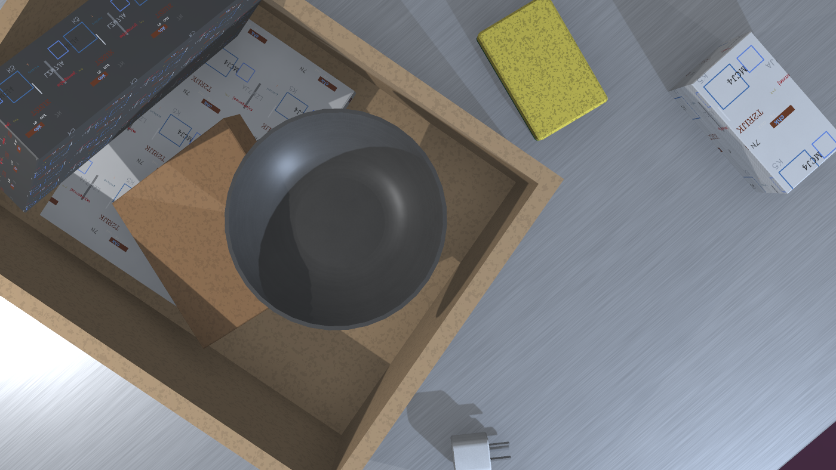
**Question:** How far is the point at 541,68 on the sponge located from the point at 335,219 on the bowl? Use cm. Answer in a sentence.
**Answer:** It comes to 22.9 cm.

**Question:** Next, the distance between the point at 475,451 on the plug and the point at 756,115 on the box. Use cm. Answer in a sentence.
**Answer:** I'd say 36.7 cm.

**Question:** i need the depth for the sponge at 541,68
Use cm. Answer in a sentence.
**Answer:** It's roughly 88.2 cm from the lens.

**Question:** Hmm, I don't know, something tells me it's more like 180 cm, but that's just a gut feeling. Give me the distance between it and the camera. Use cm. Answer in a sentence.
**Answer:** I'd estimate 88.2 cm.

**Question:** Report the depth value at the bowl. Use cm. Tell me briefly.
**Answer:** Around 80.1 cm.

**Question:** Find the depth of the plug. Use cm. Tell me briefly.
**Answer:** Roughly 89.7 cm from the viewpoint.

